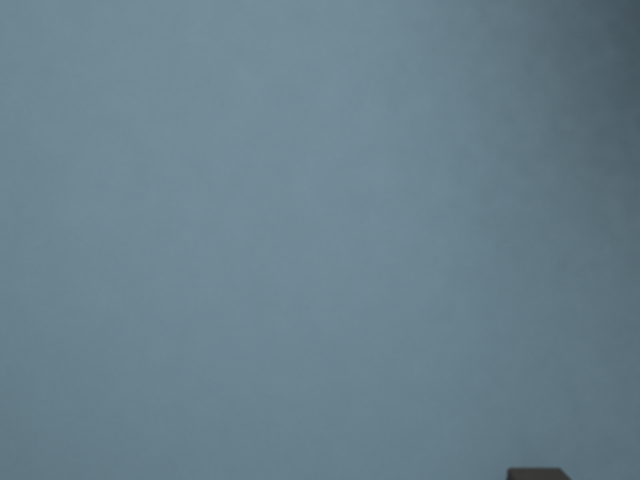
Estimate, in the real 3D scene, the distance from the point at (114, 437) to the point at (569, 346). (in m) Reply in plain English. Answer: As the crow flies, the point at (114, 437) to the point at (569, 346) is 0.078 m.
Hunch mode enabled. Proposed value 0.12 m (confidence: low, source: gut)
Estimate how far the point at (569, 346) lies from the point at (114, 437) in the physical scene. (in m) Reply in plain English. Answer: The segment joining the point at (114, 437) and the point at (569, 346) has a length of 0.078 m.
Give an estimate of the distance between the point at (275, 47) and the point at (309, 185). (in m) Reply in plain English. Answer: A straight line from the point at (275, 47) to the point at (309, 185) would be 0.022 m long.
